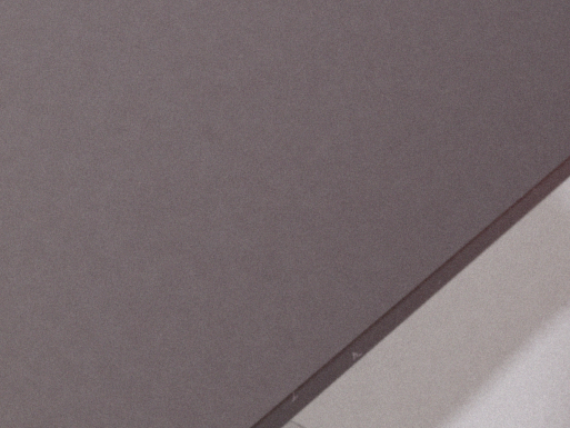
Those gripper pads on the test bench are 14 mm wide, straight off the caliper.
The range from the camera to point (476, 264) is 593 mm.
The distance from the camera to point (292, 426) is 503 mm.
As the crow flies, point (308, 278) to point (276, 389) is 32 mm.
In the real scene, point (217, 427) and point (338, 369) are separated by 51 mm, point to point.
